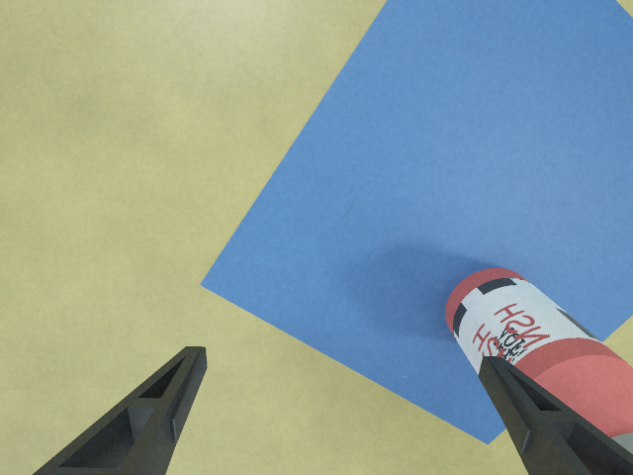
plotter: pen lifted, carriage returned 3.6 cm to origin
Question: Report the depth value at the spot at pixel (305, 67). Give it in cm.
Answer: 21 cm

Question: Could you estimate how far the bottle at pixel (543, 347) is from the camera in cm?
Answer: 18 cm

